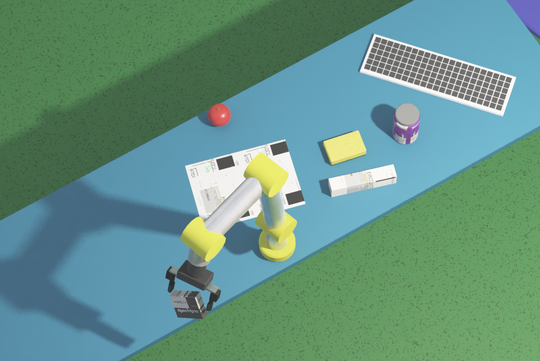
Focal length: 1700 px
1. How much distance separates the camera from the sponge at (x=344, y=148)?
4.84 m
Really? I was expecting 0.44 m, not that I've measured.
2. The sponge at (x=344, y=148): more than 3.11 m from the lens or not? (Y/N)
Y
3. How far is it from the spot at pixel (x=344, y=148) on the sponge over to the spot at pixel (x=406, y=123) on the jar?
0.2 m
